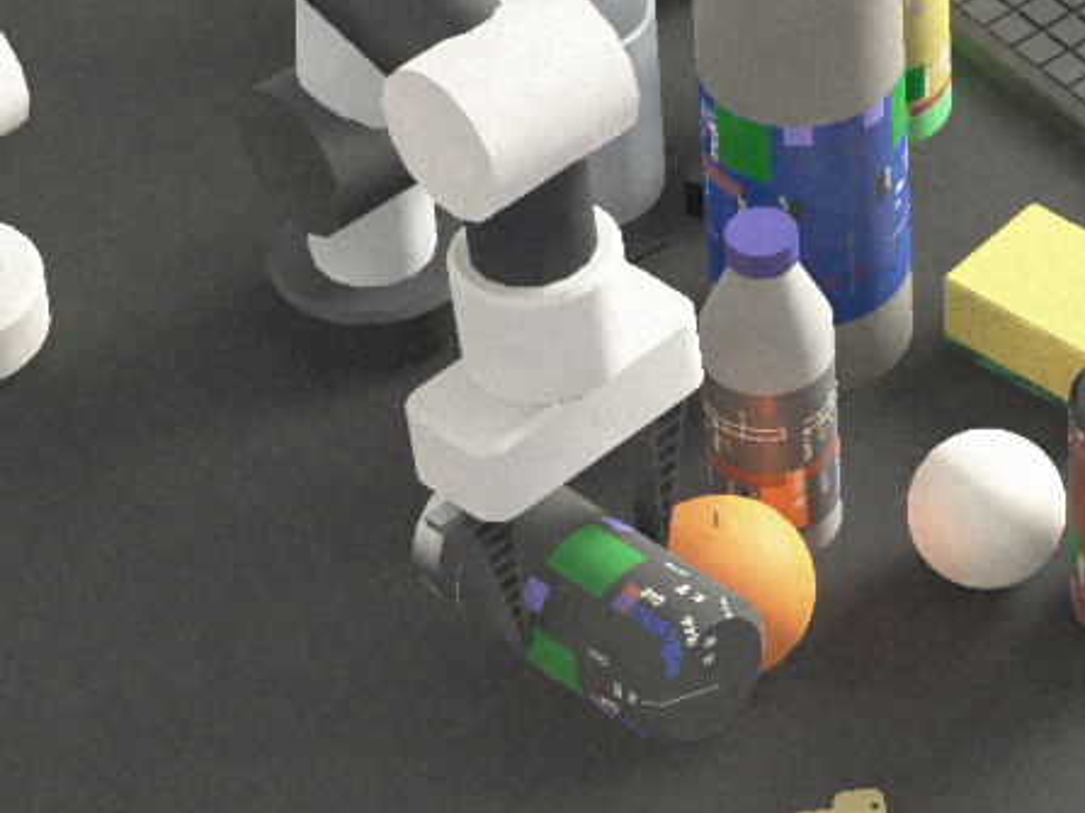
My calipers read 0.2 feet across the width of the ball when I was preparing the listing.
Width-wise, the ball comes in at 0.2 feet.
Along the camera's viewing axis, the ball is 9 feet out.
